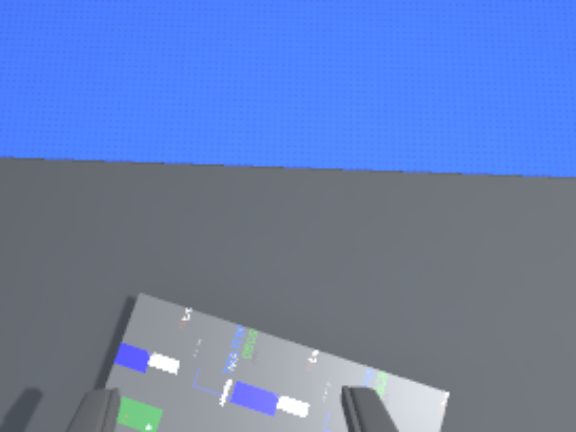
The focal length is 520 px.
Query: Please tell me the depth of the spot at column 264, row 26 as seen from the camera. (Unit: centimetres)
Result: approx. 160.1 centimetres
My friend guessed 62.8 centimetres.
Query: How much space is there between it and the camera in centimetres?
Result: approx. 160.1 centimetres
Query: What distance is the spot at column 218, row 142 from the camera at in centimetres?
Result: approx. 147 centimetres
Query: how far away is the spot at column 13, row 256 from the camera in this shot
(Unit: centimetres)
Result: approx. 41 centimetres
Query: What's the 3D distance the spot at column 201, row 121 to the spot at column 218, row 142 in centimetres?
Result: approx. 7.9 centimetres
